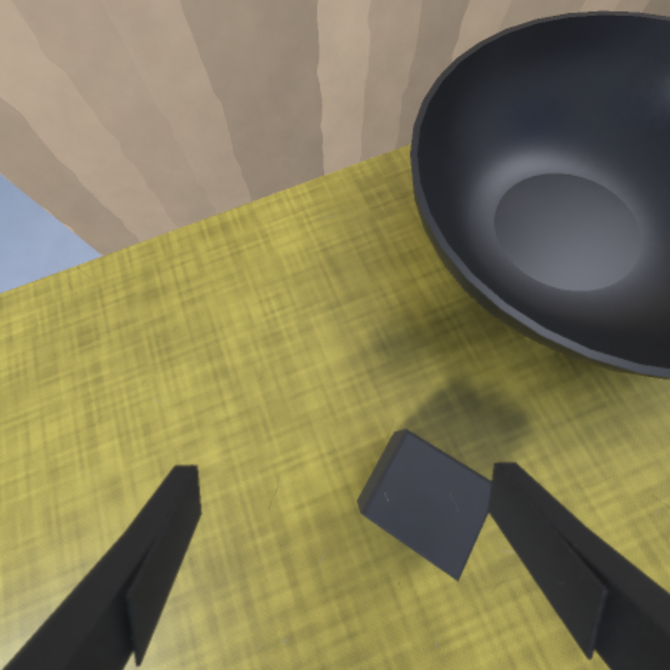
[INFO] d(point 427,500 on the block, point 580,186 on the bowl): 19 centimetres.
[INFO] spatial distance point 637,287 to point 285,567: 21 centimetres.
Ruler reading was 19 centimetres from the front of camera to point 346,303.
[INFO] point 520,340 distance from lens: 18 centimetres.
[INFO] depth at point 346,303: 19 centimetres.
